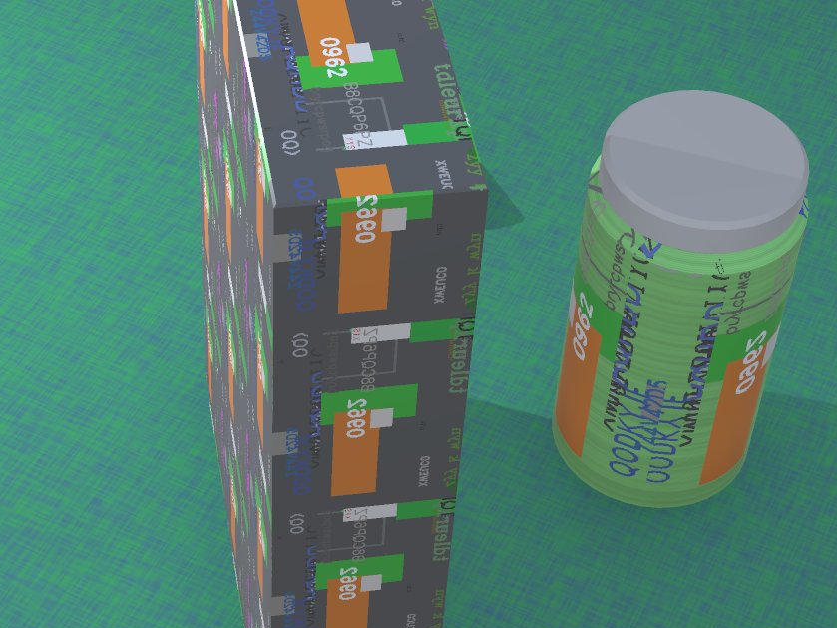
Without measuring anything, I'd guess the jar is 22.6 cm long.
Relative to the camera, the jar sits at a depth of 73.9 cm.
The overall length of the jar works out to 16.3 cm.
